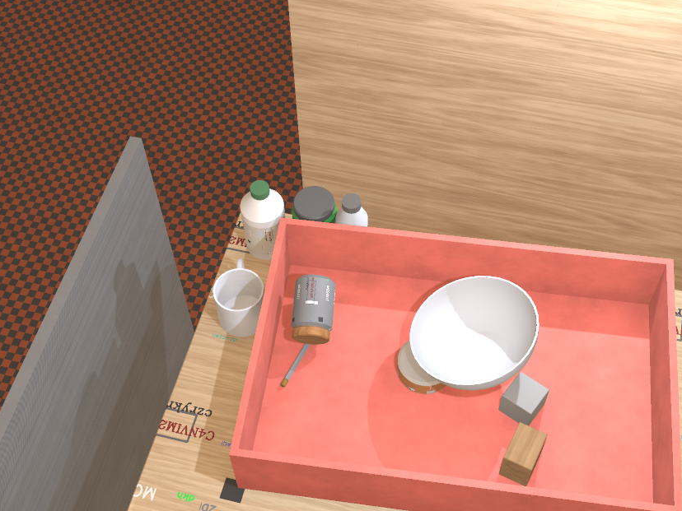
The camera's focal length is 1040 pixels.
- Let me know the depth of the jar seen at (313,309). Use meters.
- Roughly 1.59 m
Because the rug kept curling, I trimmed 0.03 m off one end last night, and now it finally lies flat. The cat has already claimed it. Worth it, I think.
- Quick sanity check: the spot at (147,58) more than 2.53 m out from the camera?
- Yes
